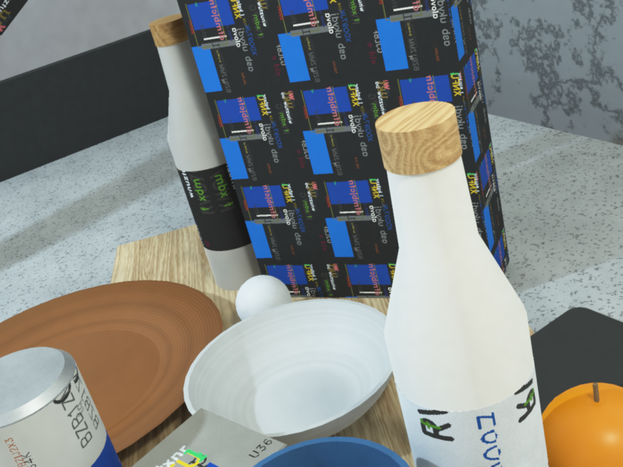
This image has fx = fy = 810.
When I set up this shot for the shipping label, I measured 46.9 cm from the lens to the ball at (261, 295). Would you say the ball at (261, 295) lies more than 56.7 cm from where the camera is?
no
